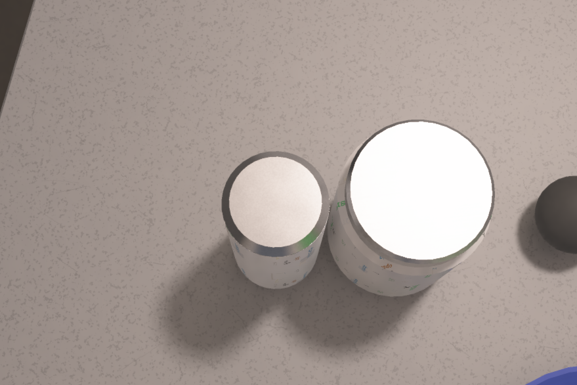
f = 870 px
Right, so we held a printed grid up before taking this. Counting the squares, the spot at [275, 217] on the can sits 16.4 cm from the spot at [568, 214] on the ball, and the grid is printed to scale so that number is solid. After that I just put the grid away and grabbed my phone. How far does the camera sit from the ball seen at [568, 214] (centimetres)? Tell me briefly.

43.2 cm.

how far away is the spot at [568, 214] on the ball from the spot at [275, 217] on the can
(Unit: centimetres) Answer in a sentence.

That's given as 16.4 cm.

